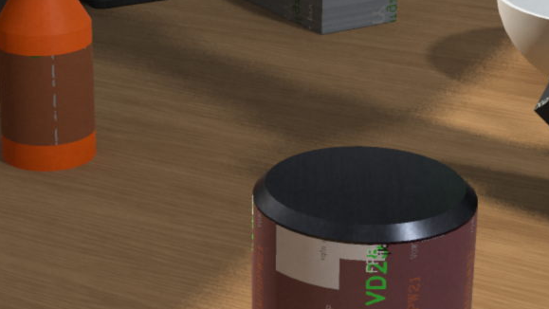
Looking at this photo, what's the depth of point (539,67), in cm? 88.2 cm
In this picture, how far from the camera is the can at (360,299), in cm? 44.7 cm
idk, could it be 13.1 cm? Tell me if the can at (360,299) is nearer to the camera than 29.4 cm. no
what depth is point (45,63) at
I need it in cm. 73.7 cm
